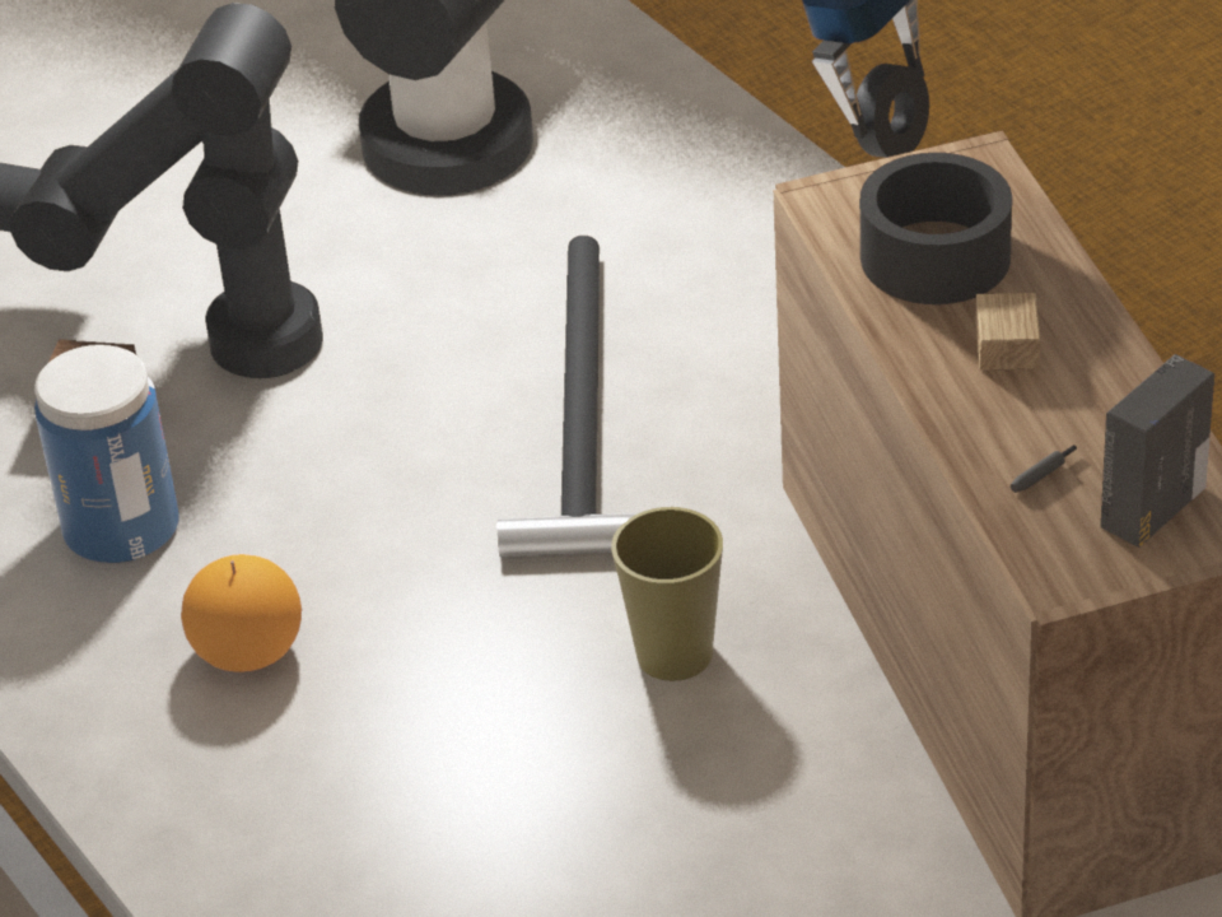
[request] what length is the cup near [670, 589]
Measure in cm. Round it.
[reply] approx. 12 centimetres
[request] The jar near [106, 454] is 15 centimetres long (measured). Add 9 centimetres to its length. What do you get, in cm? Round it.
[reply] 24 centimetres
